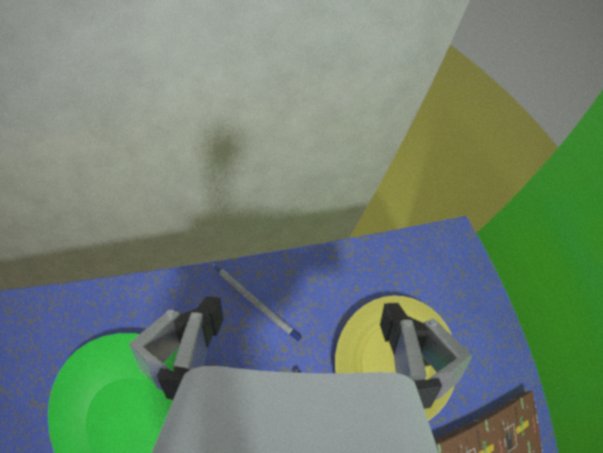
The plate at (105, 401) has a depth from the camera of 210 mm.
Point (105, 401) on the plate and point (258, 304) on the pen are 211 mm apart.
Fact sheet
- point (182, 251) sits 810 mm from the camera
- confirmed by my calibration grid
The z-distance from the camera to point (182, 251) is 810 mm.
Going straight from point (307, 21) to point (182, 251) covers 705 mm.
